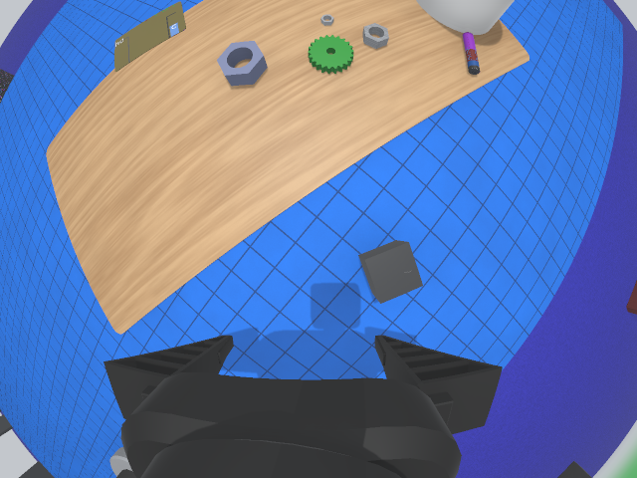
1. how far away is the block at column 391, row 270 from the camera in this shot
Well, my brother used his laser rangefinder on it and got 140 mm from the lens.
140 mm
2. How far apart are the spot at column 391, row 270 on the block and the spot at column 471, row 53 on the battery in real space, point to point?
177 mm
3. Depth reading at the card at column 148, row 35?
160 mm
